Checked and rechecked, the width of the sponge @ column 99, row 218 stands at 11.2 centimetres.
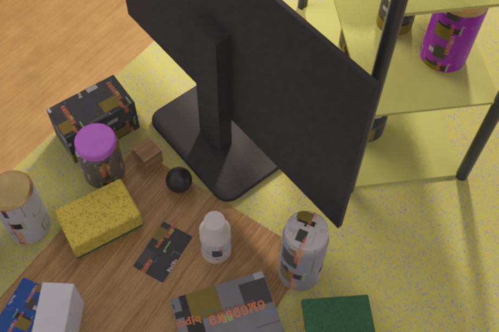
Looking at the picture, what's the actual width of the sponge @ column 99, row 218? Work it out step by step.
True span ≈ 11.2 cm (given)
No estimate is needed, so the answer is 11.2 cm.
